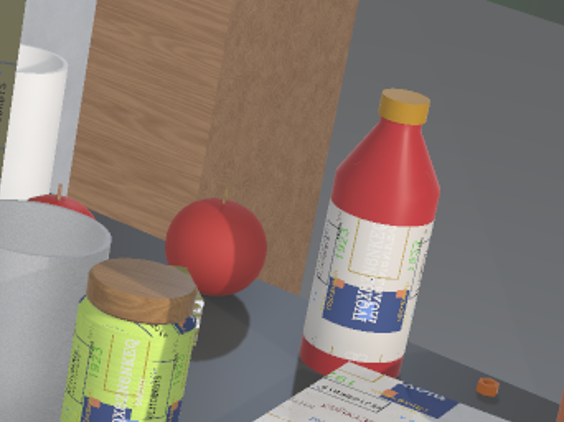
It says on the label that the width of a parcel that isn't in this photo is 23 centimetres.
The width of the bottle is 6 centimetres.
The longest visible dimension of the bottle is 17 centimetres.
